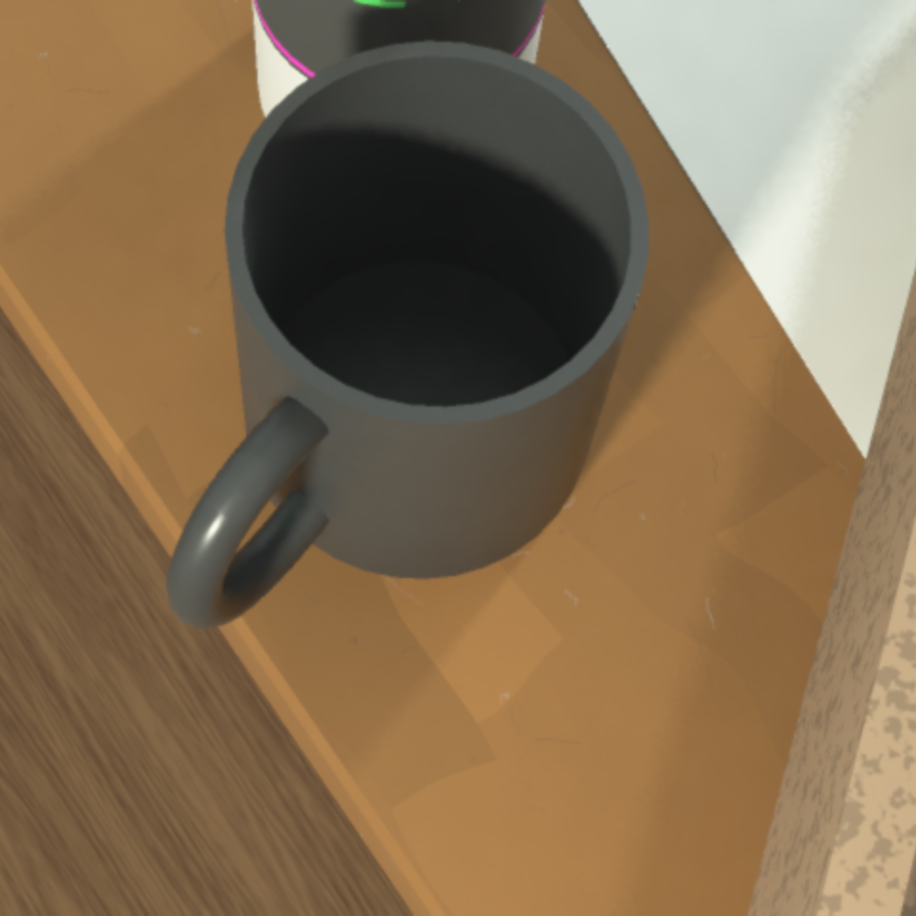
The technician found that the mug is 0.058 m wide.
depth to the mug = 0.394 m.
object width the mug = 0.058 m.
